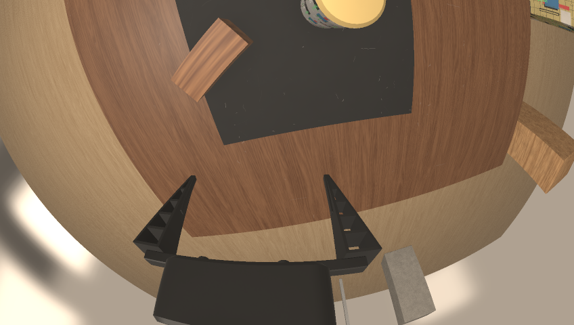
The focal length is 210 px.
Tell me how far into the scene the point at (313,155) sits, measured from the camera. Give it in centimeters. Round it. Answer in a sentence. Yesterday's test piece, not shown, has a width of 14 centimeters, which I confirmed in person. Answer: I'd say 37 centimeters.
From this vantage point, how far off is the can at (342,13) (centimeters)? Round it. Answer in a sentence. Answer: The can at (342,13) sits about 14 centimeters away.
